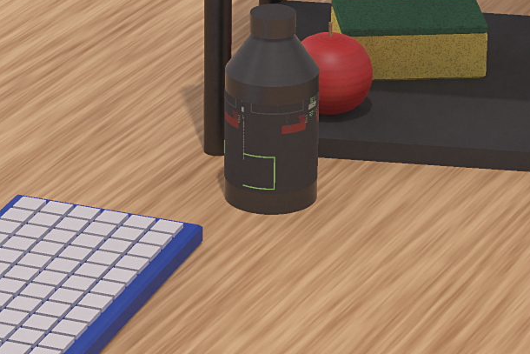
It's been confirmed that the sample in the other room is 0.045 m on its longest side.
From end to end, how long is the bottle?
~0.14 m.
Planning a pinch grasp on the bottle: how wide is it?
~0.06 m.
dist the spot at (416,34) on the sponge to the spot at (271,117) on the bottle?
~0.22 m.
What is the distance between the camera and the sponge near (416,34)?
~2.19 m.
